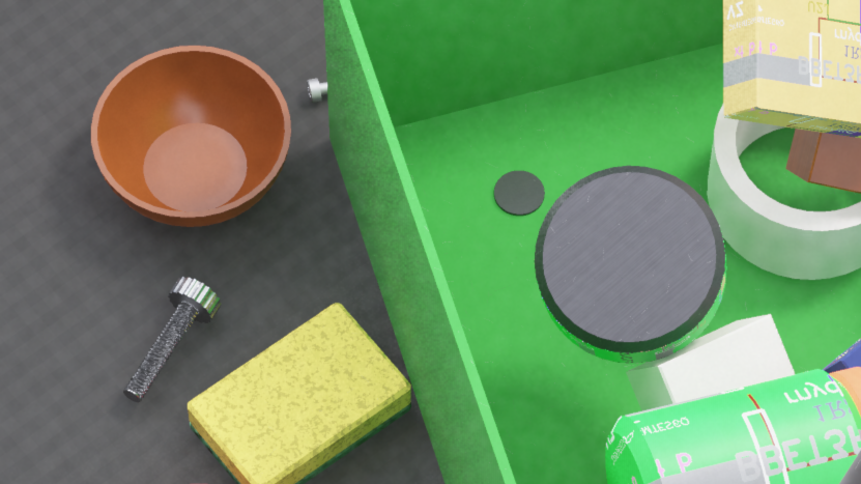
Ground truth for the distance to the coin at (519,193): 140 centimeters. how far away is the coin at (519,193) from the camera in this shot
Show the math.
Depth ≈ 140.0 cm (your figure)
Answer: 140.0 cm
